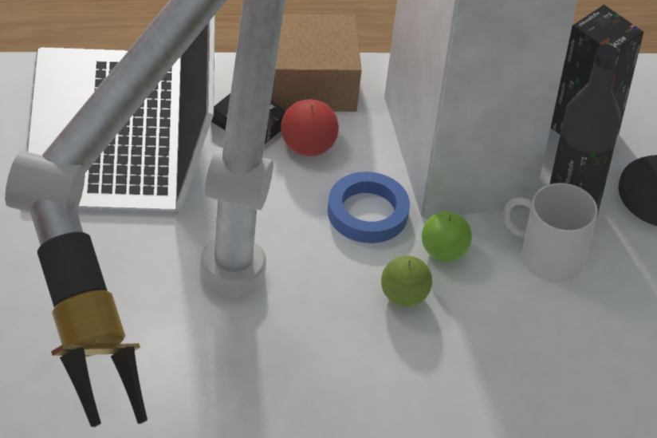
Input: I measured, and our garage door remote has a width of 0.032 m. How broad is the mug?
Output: 0.11 m wide.
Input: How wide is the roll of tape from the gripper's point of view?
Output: Around 0.11 m across.
